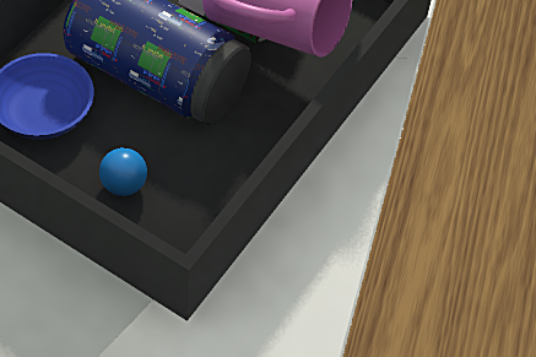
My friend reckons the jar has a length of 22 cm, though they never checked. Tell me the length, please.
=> 16.5 cm end to end.
